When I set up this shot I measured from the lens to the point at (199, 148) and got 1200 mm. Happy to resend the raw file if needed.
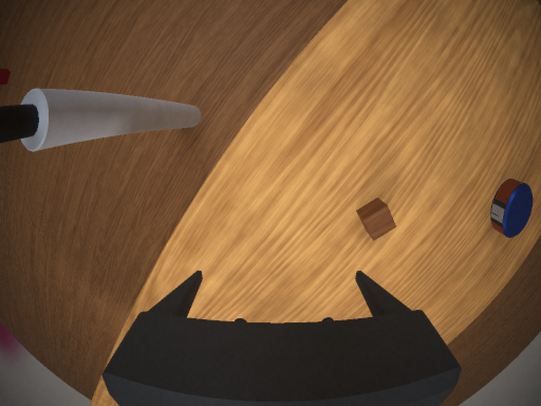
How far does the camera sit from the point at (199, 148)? 1200 mm.
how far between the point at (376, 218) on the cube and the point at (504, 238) 377 mm.
